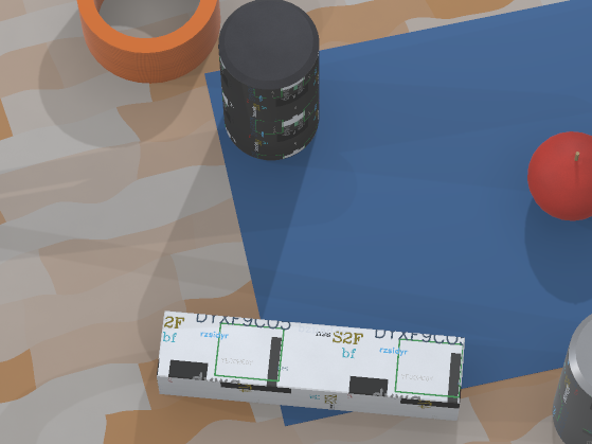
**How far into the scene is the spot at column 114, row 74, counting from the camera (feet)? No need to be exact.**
6 feet

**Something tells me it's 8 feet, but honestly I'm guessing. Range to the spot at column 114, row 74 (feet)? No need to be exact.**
6 feet

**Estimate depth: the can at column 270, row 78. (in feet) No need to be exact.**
5 feet

